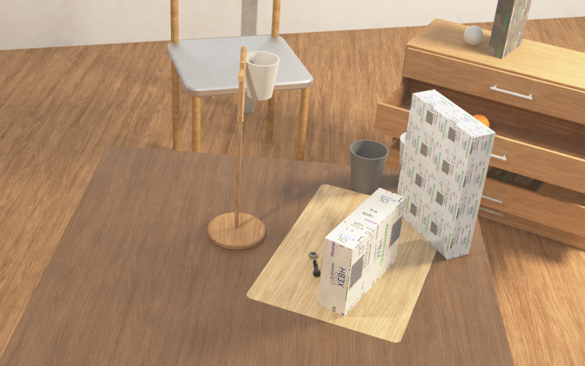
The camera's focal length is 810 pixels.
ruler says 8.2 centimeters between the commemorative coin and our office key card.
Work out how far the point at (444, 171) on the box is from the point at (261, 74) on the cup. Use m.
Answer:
0.42
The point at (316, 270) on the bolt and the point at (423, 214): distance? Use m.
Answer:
0.28
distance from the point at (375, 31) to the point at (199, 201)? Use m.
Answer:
2.84
